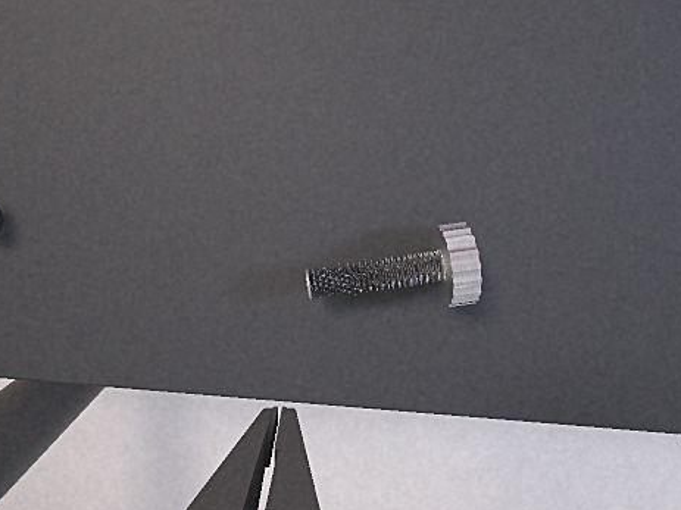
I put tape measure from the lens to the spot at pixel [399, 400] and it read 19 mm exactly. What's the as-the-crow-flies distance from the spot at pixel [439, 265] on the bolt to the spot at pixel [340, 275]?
3.3 cm
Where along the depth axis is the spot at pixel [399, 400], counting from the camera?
19 mm can't be right. It looks like about 19 cm.
